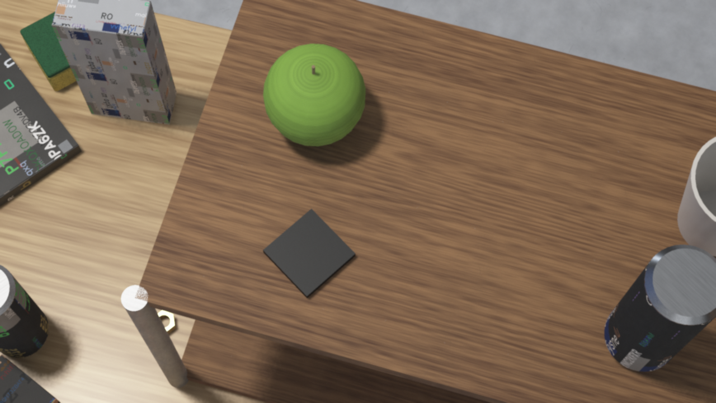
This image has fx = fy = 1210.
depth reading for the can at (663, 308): 751mm
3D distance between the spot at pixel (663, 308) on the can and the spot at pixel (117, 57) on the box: 570mm
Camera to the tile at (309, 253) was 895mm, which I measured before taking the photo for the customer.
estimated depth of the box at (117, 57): 1096mm
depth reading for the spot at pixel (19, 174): 1181mm
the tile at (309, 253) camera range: 895mm
